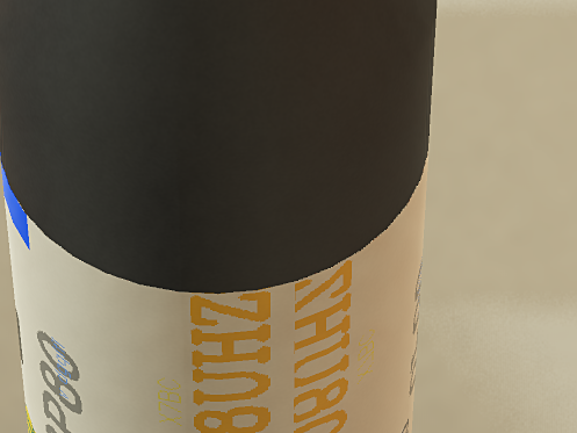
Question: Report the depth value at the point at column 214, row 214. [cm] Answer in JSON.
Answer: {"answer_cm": 48.3}

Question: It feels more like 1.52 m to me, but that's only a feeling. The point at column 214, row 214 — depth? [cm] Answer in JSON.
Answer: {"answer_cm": 48.3}

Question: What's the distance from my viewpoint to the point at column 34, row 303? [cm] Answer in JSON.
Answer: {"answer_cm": 52.8}

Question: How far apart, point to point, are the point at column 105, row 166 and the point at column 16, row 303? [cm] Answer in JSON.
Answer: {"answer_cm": 7.2}

